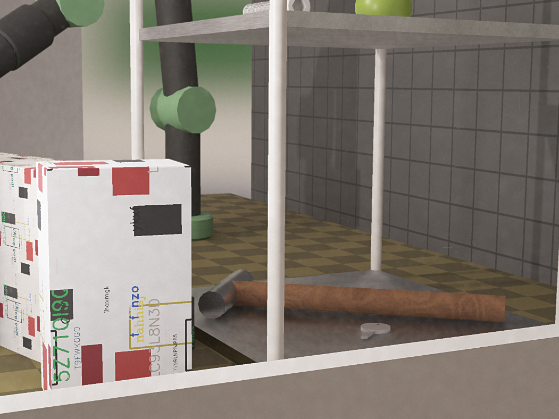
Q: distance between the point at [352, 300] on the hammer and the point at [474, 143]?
The distance from the point at [352, 300] on the hammer to the point at [474, 143] is 0.499 meters.
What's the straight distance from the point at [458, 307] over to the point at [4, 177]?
The Euclidean distance from the point at [458, 307] to the point at [4, 177] measures 0.428 meters.
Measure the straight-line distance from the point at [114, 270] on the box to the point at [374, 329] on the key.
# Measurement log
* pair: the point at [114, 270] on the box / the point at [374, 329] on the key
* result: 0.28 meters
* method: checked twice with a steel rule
Between the point at [114, 270] on the box and the point at [374, 329] on the key, the distance is 0.28 meters.
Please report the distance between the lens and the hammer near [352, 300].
In camera coordinates, the hammer near [352, 300] has a depth of 0.916 meters.
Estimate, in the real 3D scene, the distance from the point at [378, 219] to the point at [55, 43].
A straight line from the point at [378, 219] to the point at [55, 43] would be 5.376 meters long.
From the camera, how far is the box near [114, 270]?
The box near [114, 270] sits 0.678 meters from the camera.
